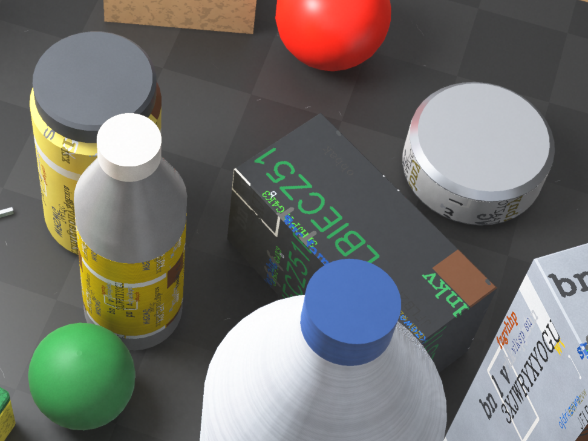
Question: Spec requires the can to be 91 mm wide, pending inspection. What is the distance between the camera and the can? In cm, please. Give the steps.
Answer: Actual size ≈ 8.4 cm
Opposite edges: (410, 124), (544, 182)
Size in the image = √((544 - 410)² + (182 - 124)²) = 146 px
Focal length ≈ 1340 px
Depth = focal length · actual size / size in the image = 1340 · 8.4 / 146 = 77.1 cm
